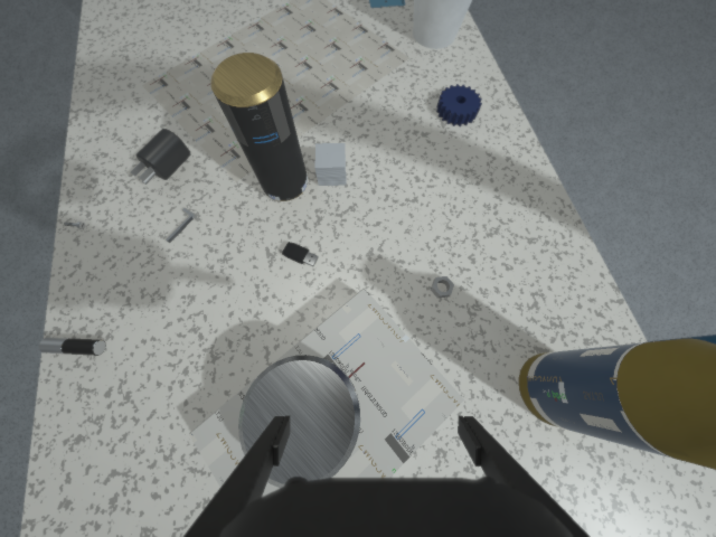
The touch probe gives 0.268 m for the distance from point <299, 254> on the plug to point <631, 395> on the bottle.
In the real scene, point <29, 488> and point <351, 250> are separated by 0.341 m, point to point.
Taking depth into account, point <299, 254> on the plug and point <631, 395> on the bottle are 0.268 m apart.
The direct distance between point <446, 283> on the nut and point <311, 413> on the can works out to 0.176 m.
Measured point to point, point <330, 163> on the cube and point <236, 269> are 0.149 m apart.
